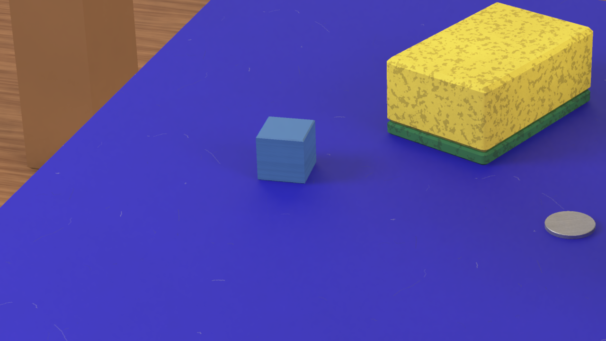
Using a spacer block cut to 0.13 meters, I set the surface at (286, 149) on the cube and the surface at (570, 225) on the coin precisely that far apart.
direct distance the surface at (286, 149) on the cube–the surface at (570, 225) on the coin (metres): 0.13
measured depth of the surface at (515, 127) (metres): 0.835
